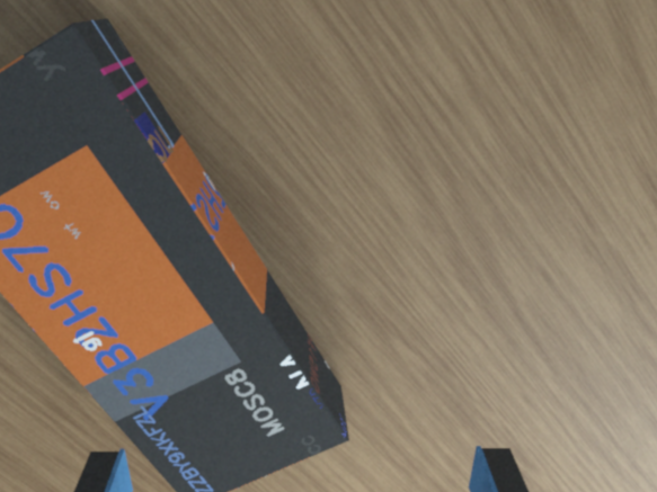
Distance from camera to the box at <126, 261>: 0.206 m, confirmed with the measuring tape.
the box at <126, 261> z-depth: 0.206 m
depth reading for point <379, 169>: 0.24 m
